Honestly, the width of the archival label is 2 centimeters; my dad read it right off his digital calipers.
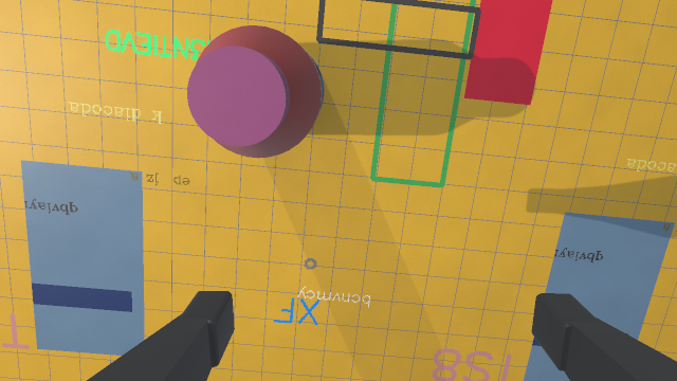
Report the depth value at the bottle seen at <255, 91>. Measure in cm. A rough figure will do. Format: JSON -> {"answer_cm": 13}
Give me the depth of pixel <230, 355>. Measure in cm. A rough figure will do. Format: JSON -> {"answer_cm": 28}
